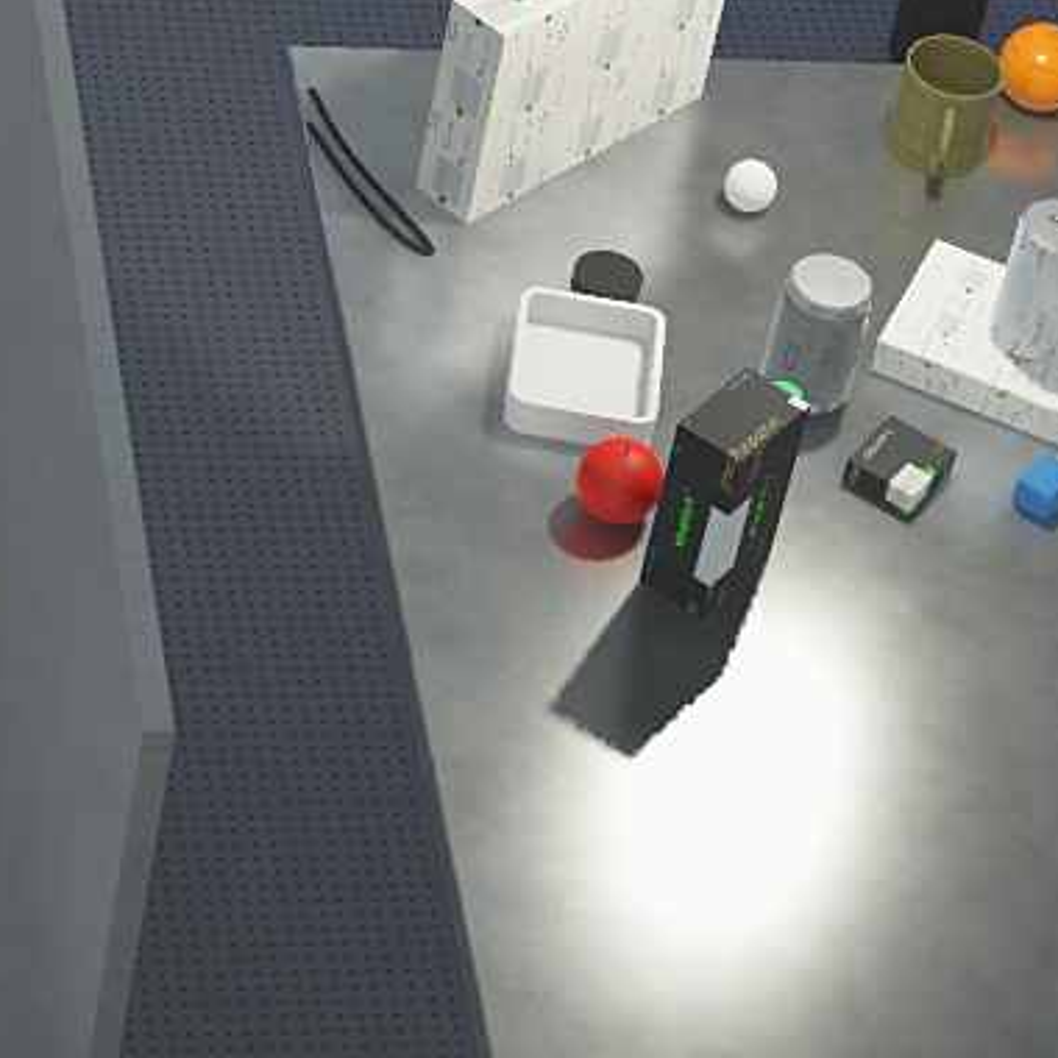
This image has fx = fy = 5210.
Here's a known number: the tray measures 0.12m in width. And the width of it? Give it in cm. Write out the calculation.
True size = 12.0 cm (from the question)
So the width is 12.0 cm.
